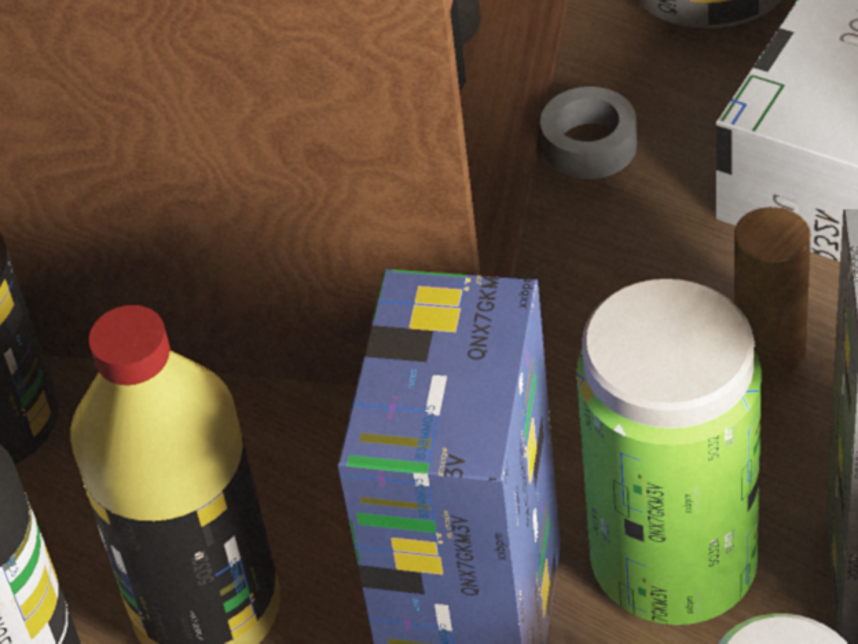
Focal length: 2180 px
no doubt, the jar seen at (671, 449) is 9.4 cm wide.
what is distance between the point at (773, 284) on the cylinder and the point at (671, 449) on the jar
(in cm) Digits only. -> 21.9
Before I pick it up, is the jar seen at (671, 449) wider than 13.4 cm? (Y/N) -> N
